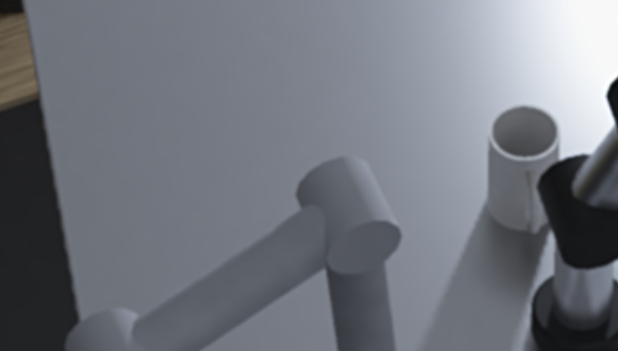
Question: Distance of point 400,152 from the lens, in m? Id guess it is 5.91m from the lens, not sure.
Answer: 5.1m

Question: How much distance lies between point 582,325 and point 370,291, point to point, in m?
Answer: 0.53m

